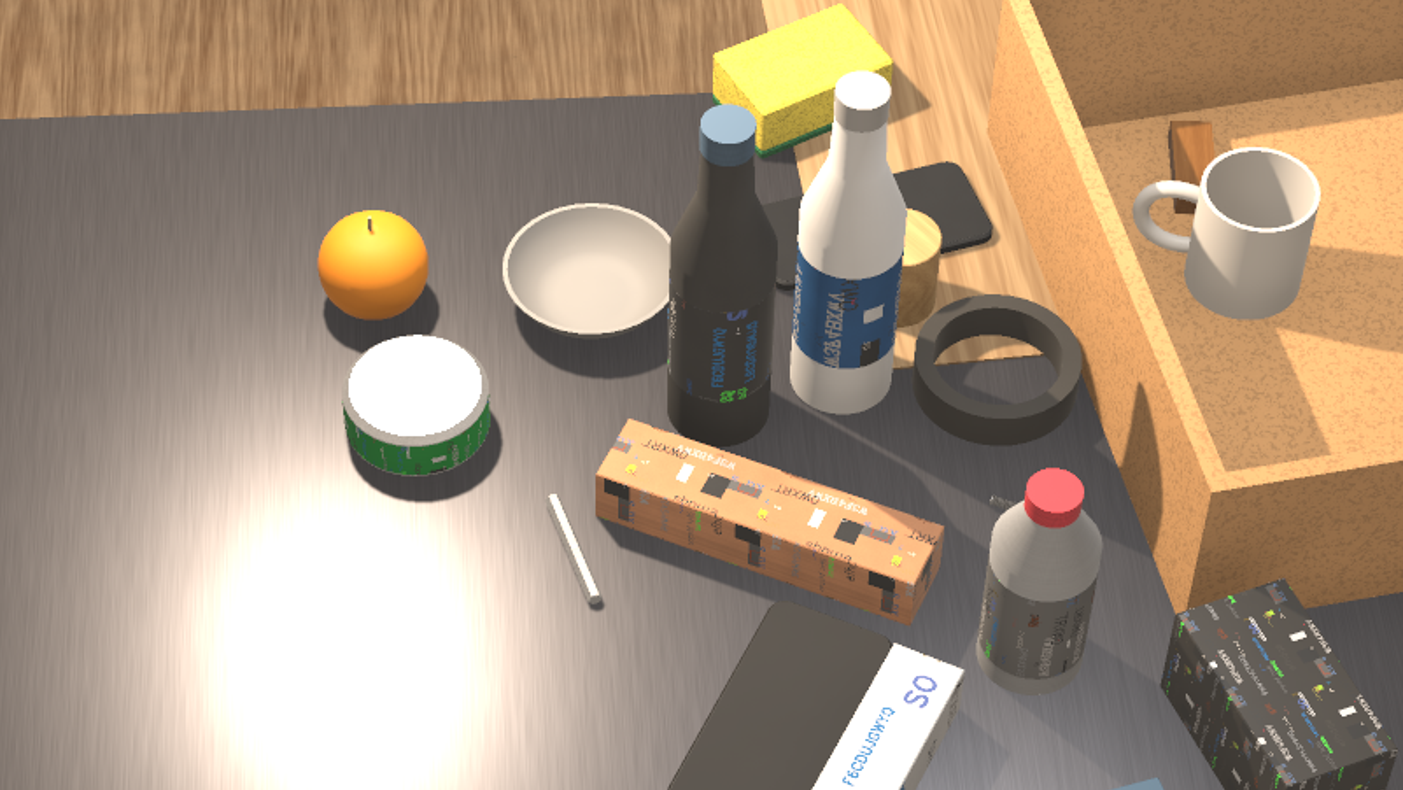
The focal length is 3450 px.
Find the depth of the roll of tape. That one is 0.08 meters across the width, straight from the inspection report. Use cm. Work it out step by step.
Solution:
True span ~ 8.0 cm (as stated)
Endpoints: (915, 361), (1077, 379)
Span in pixels = sqrt((1077 - 915)**2 + (379 - 361)**2) = 163 px
Depth = focal length * true span / span in pixels = 3450 * 8.0 / 163 = 169.3 cm
